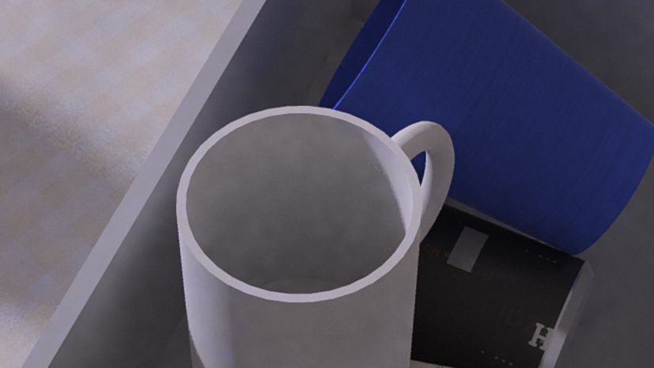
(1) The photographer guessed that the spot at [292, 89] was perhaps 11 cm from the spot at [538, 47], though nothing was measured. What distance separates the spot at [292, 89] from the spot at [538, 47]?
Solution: That's roughly 13.6 cm.
